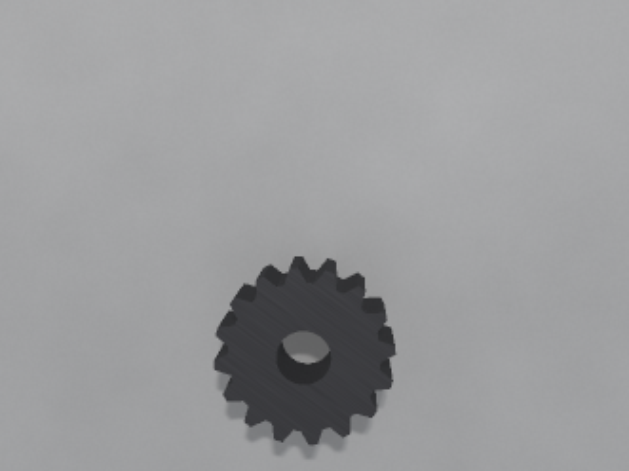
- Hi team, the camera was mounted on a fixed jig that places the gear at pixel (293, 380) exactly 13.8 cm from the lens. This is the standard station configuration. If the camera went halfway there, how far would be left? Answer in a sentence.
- That comes to 6.9 cm.
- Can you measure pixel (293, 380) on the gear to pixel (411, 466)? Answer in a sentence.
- I get 2.9 cm.
